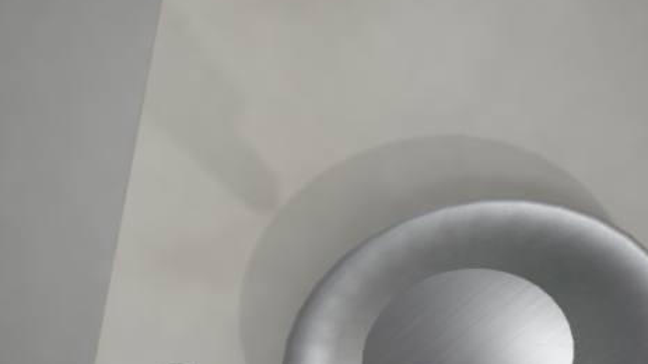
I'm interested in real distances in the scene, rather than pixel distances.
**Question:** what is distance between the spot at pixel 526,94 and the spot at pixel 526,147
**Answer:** 20 mm

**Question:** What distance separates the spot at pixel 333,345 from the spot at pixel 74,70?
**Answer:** Estimated: 819 mm.

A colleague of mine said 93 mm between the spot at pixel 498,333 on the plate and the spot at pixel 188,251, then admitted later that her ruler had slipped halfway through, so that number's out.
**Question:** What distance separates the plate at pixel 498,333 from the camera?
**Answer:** It's 195 mm away.

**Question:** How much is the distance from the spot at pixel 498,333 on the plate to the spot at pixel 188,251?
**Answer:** Around 134 mm, point to point.

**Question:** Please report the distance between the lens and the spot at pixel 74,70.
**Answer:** The spot at pixel 74,70 sits about 807 mm away.

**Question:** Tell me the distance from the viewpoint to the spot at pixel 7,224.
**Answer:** Approximately 869 mm.

